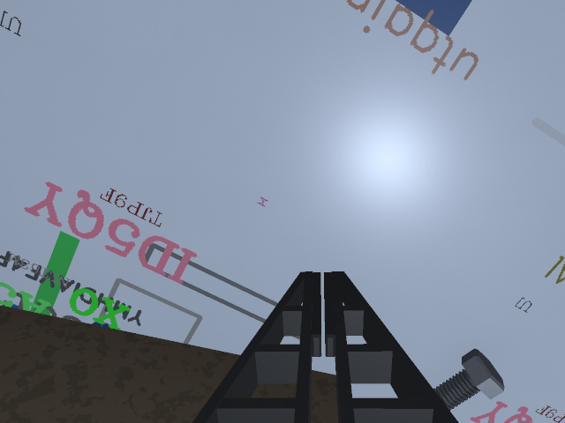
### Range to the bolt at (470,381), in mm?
about 122 mm

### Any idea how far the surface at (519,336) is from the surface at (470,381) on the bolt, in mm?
about 21 mm

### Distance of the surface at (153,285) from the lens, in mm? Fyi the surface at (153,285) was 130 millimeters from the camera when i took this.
130 mm

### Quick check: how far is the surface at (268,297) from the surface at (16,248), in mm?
about 77 mm

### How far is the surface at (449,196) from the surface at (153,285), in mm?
about 93 mm

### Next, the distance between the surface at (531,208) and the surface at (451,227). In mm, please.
about 23 mm

